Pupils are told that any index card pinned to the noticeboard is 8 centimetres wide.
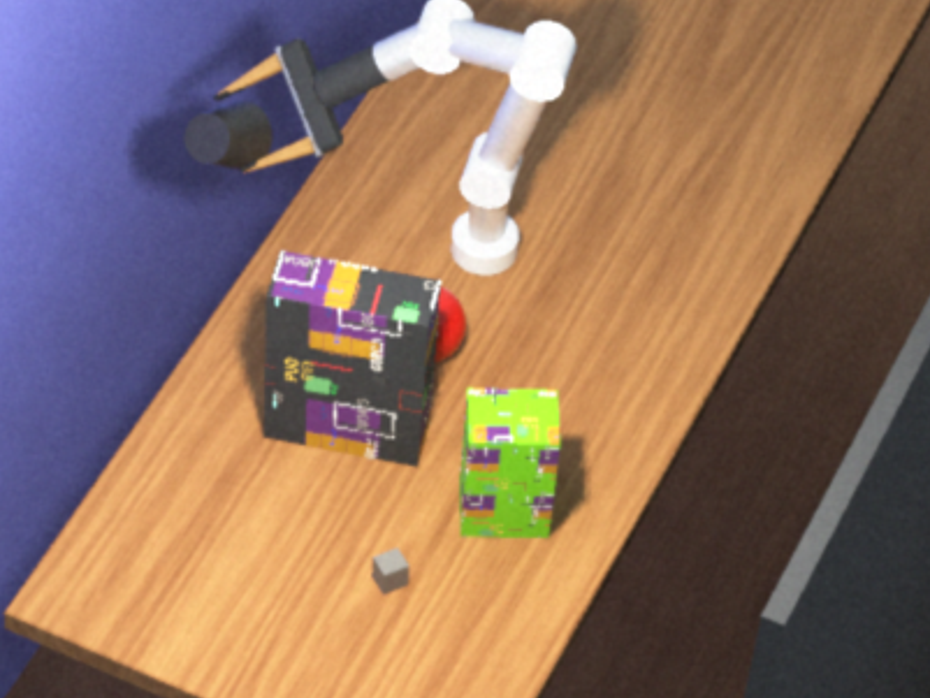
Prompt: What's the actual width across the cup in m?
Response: 0.06 m.

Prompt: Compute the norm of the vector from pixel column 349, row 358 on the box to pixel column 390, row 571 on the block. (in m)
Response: 0.21 m.

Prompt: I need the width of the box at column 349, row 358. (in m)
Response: 0.17 m.

